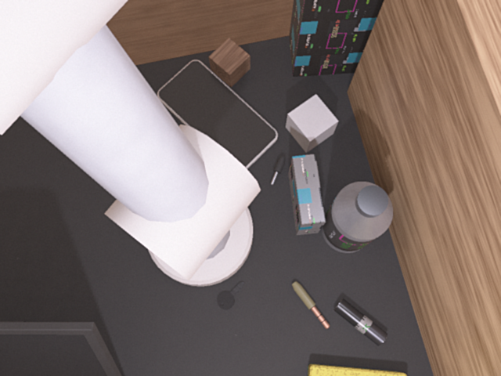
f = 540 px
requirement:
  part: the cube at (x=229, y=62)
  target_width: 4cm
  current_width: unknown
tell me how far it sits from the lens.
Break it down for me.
Real span ≈ 5.0 cm
Opposite edges: (216, 49), (243, 75)
Apparent span = √((243 − 216)² + (75 − 49)²) = 37 px
Distance = focal length × real span ÷ apparent span = 540 × 5.0 ÷ 37 = 73.0 cm
